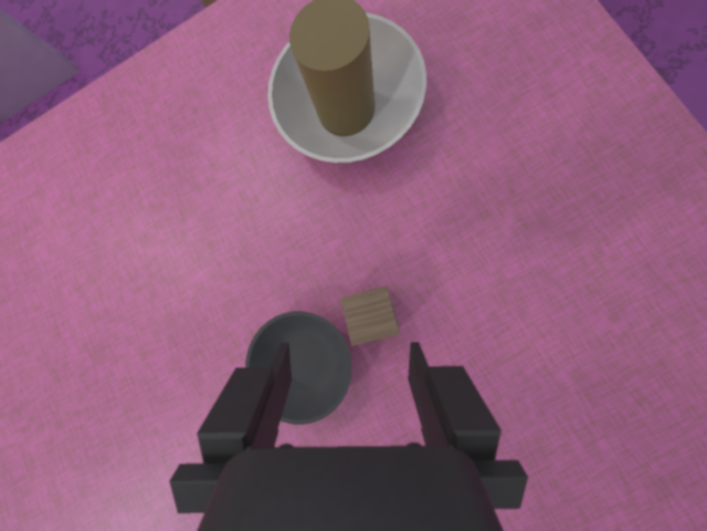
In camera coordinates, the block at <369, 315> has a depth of 19cm.
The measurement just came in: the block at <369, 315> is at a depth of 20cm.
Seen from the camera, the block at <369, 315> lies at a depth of 20cm.
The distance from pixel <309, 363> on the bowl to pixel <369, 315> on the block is 7cm.
